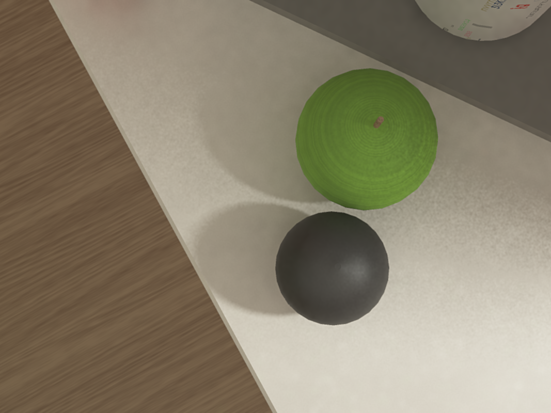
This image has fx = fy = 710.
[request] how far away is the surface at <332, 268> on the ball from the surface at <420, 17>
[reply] 138 mm
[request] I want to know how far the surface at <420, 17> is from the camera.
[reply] 344 mm
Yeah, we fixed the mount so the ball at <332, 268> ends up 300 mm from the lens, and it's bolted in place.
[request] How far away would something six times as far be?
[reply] 1800 mm
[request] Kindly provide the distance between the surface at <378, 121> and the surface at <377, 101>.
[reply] 16 mm
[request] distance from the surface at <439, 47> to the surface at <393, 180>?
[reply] 92 mm
